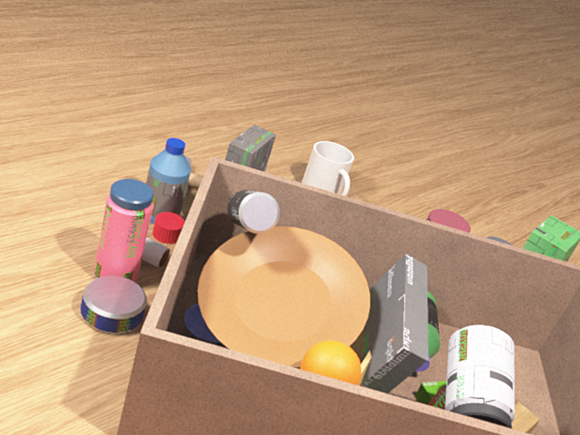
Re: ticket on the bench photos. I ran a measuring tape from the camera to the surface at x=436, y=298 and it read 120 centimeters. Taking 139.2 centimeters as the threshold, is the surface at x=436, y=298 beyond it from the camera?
no
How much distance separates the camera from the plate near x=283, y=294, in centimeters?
100.5 centimeters
